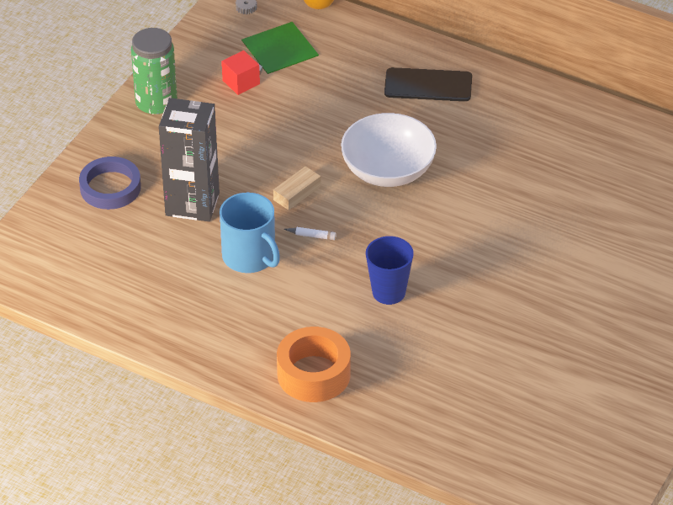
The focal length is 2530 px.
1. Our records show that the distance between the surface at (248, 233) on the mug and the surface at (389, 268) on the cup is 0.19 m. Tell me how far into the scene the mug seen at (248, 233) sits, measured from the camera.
It's 3.28 m away.
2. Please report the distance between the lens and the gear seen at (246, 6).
3.69 m.
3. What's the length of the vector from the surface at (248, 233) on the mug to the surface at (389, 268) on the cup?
Straight line: 0.19 m.
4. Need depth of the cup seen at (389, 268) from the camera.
The depth is 3.3 m.
